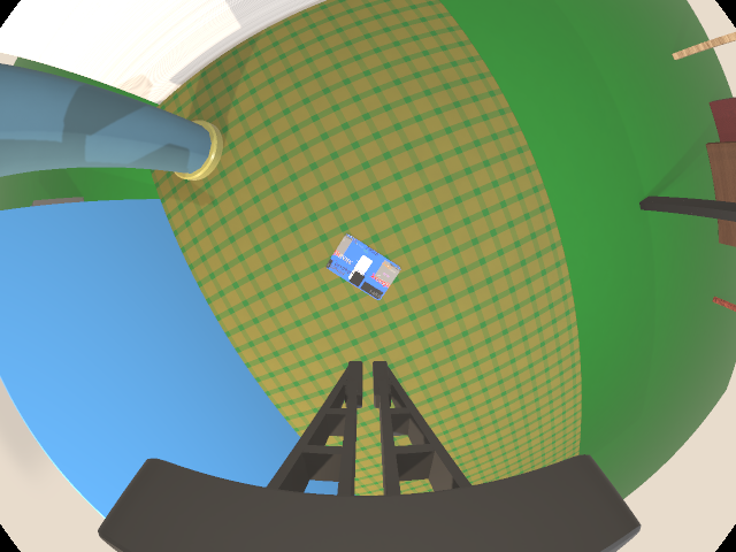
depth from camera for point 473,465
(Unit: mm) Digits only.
456
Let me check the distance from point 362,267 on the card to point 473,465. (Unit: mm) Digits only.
478
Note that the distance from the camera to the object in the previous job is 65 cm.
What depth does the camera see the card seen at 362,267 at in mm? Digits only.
363
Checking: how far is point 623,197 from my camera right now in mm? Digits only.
886
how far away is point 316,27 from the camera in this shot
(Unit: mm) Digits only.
282
